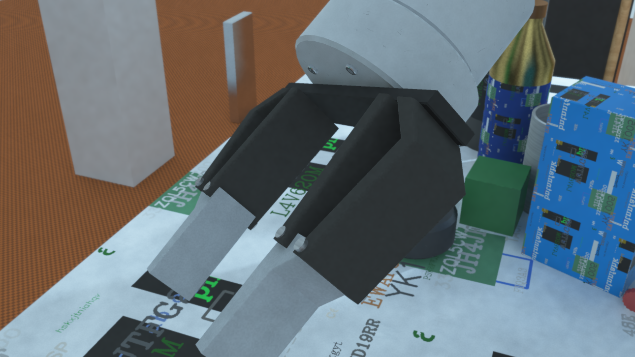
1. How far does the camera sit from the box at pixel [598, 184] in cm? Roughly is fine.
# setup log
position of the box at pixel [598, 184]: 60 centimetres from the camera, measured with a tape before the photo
60 centimetres.
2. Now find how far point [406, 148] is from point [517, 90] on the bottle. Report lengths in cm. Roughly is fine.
59 centimetres.
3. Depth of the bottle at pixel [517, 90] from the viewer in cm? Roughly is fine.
76 centimetres.
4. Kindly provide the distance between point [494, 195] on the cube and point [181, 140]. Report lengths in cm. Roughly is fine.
287 centimetres.
